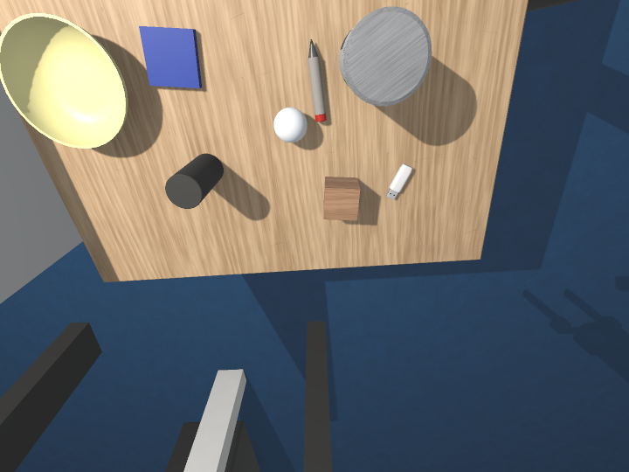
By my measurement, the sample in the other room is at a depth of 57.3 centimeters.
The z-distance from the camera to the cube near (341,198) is 40.2 centimeters.
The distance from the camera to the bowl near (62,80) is 38.1 centimeters.
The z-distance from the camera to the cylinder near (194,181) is 34.9 centimeters.
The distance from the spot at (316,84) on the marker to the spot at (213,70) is 12.2 centimeters.
